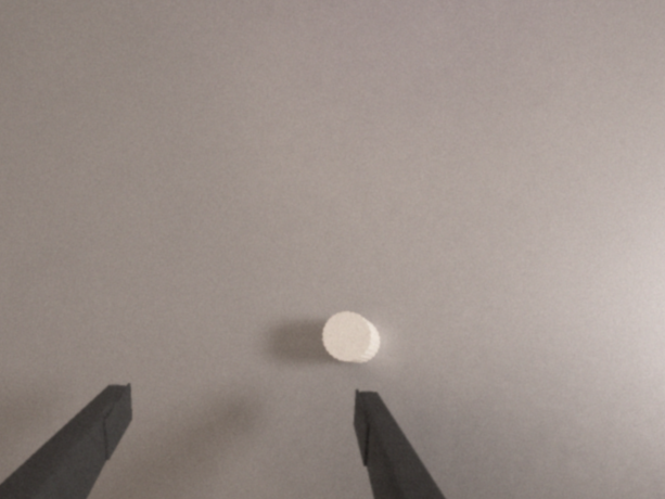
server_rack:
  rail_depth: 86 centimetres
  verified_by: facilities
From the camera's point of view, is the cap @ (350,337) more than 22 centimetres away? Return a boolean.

False

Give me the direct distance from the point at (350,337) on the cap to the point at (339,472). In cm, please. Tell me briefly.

Approximately 5.2 centimetres.

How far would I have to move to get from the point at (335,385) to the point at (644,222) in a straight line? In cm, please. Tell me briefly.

Approximately 11.9 centimetres.

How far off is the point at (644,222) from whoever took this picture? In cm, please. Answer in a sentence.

It's about 16.7 centimetres away.

